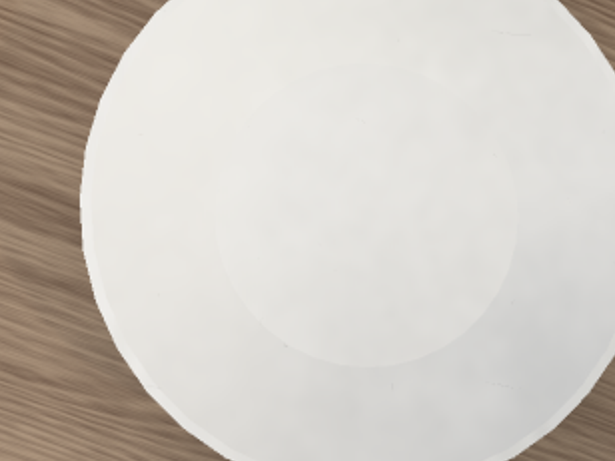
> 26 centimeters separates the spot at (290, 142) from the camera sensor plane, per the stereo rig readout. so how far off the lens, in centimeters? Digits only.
26
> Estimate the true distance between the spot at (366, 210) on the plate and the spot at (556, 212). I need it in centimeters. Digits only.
4.6
